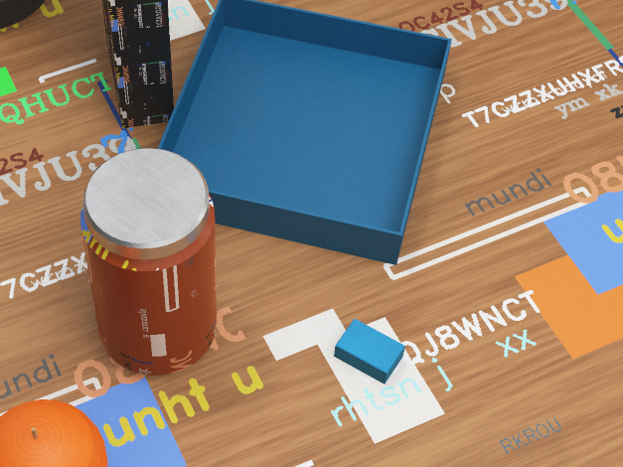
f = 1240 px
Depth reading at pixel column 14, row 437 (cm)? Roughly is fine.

70cm

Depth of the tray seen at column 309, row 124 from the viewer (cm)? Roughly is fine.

93cm

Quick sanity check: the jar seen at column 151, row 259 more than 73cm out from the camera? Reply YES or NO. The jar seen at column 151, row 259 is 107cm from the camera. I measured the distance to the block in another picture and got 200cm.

YES

